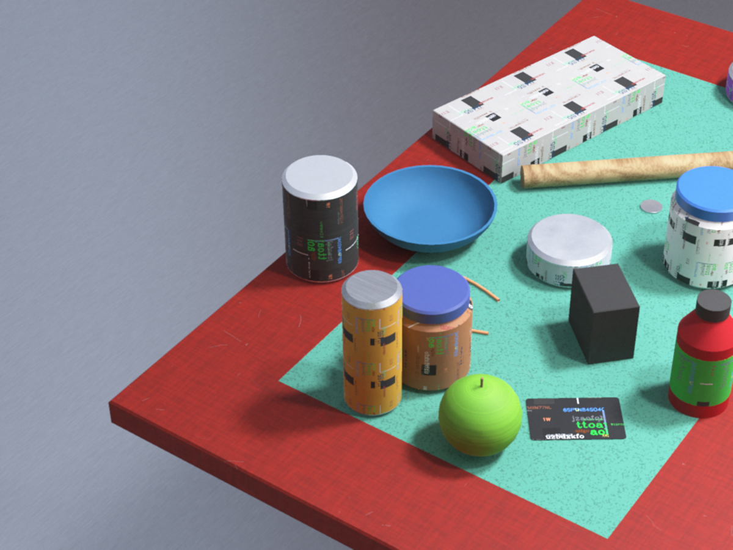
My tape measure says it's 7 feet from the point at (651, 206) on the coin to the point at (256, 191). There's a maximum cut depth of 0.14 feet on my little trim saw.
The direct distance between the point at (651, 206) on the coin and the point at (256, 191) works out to 7 feet.
